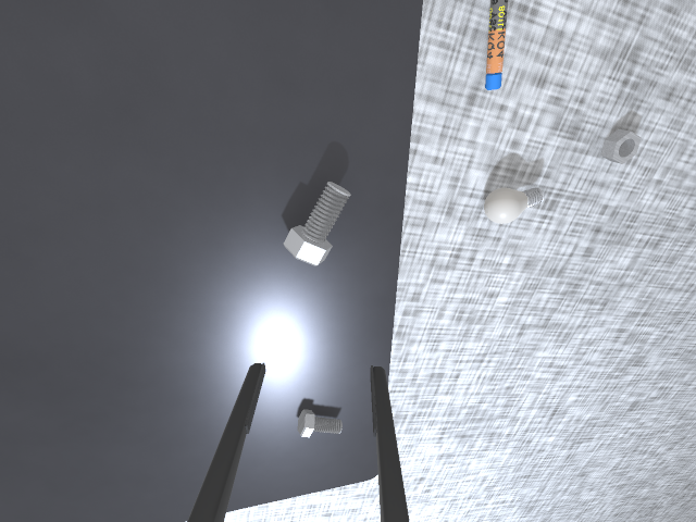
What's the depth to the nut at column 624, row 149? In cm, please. Close to 25.2 centimeters.
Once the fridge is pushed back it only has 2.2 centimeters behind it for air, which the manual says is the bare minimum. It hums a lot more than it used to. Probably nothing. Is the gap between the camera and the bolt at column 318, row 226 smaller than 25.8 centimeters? yes
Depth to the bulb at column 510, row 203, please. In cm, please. Around 23 centimeters.
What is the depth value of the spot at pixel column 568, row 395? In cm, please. Looks like 38.9 centimeters.
